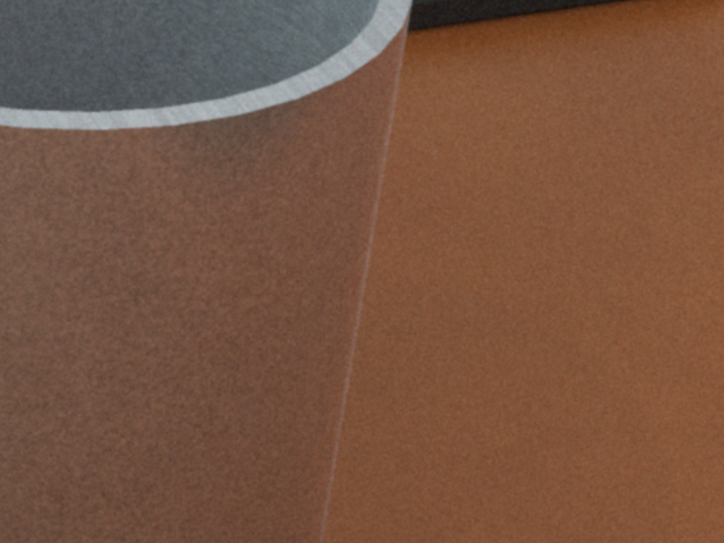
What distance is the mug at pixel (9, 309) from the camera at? 8 inches.
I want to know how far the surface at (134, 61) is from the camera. 10 inches.
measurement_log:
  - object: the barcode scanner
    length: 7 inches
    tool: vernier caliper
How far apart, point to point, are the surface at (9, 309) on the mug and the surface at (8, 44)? 3 inches.
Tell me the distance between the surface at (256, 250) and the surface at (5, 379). 1 inch.
